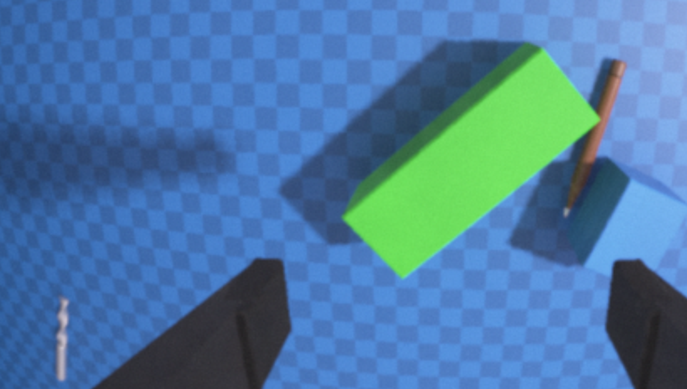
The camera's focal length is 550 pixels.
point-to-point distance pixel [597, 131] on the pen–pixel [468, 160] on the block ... 0.078 meters.
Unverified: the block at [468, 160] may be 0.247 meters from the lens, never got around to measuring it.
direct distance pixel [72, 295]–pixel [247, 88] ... 0.207 meters.
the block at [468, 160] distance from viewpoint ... 0.226 meters.
